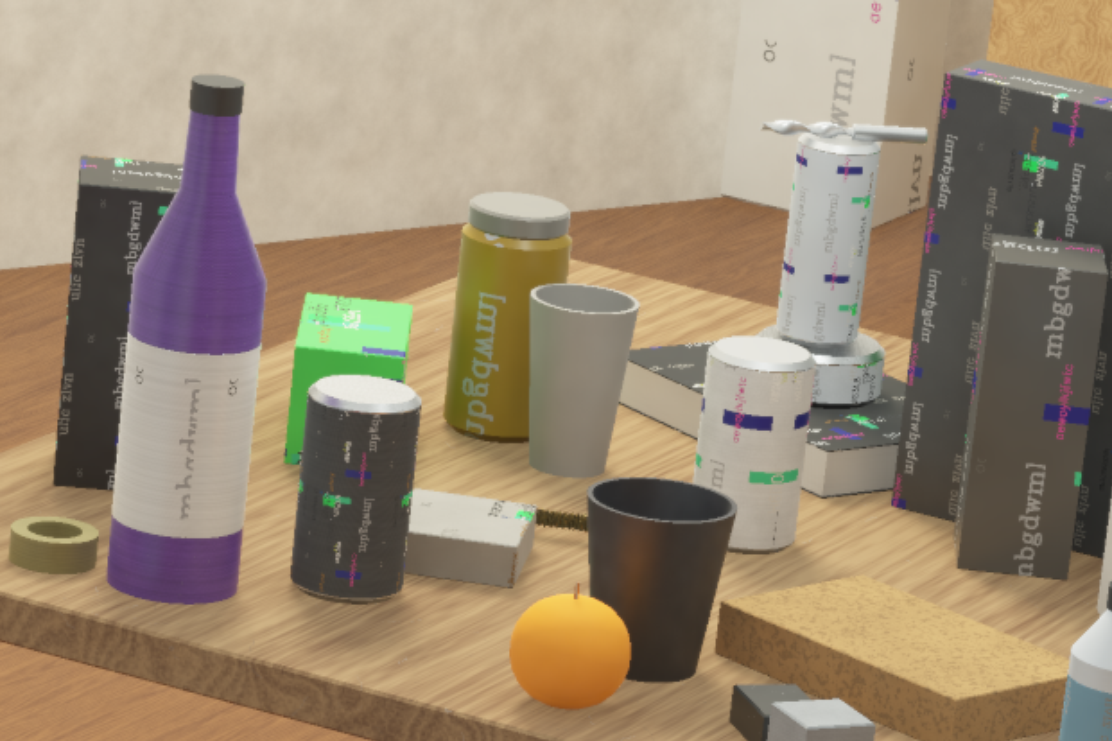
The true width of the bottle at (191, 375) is 8 cm.
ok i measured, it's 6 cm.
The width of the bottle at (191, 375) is 6 cm.
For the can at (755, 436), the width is 5 cm.
